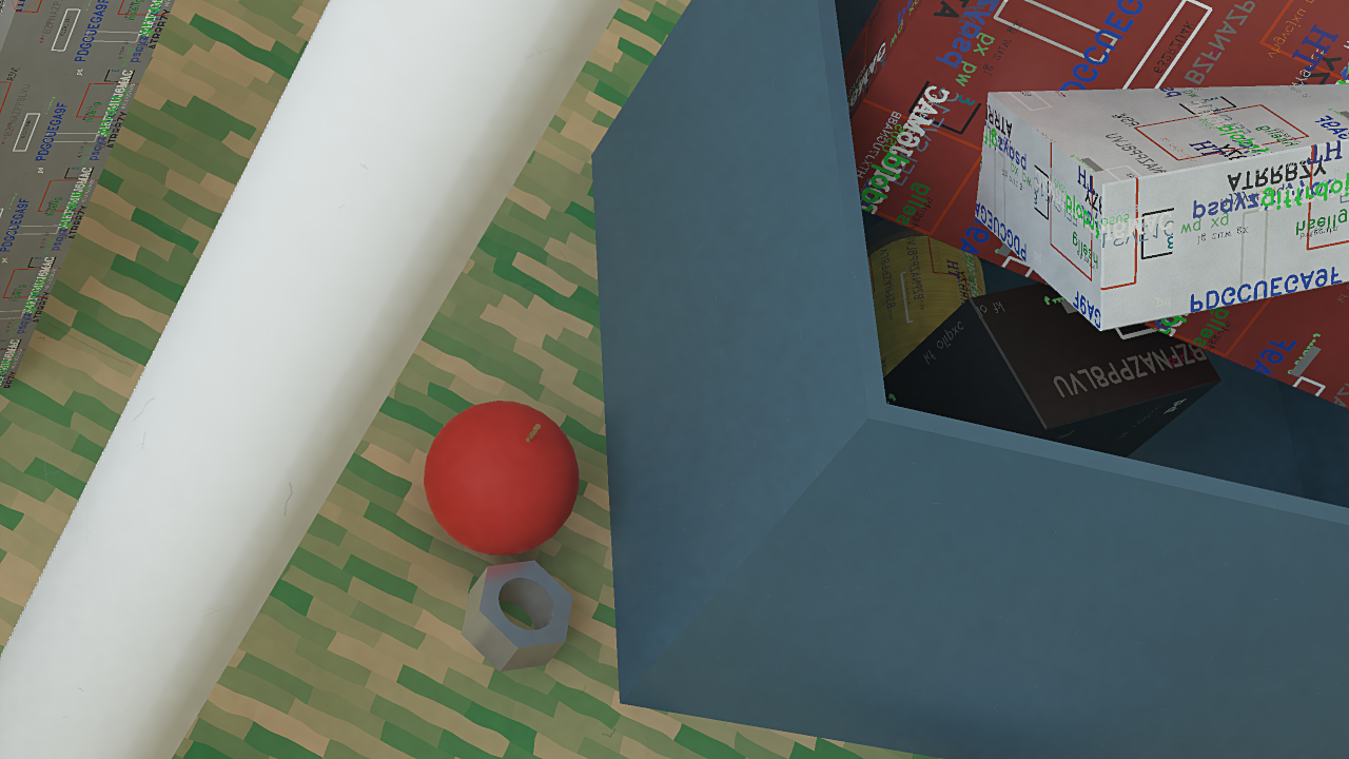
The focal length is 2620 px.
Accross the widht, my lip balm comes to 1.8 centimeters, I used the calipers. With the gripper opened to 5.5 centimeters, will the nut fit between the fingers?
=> Yes
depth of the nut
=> 108.9 centimeters
